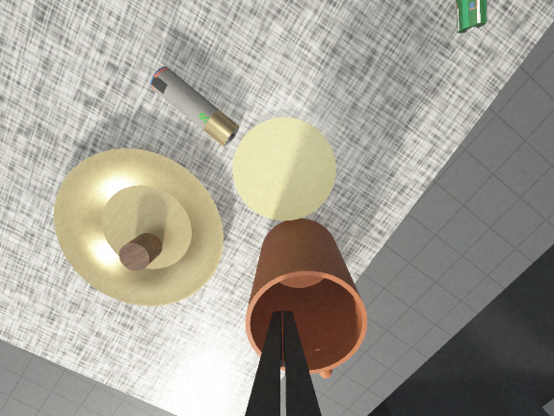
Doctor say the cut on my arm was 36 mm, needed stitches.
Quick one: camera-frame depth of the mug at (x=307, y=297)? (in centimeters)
24 centimeters
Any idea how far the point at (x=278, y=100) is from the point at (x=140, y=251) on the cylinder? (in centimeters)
17.4 centimeters
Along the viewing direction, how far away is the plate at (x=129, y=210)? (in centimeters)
24.1 centimeters
